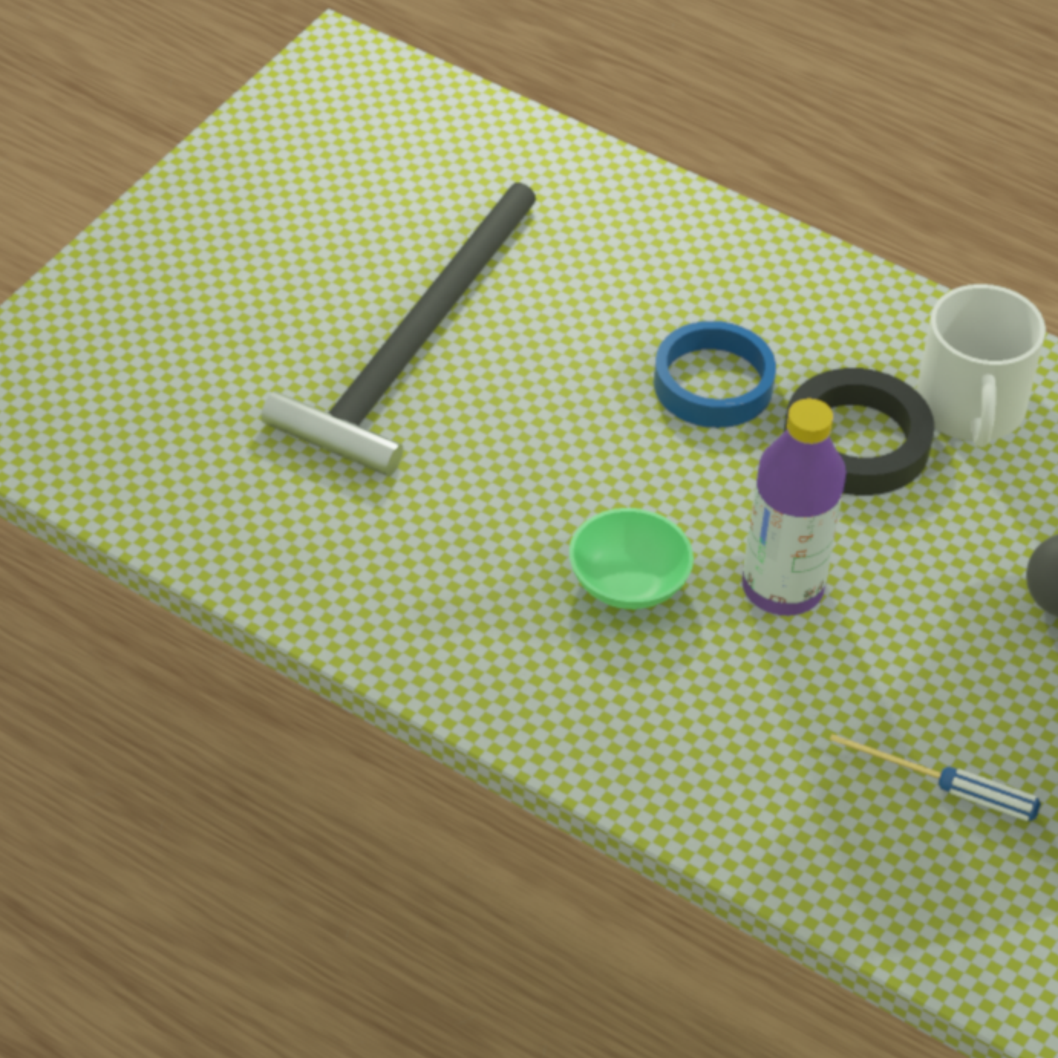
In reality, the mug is 0.3 feet wide.
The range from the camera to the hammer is 7.8 feet.
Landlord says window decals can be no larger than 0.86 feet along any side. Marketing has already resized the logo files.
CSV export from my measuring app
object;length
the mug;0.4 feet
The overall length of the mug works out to 0.4 feet.
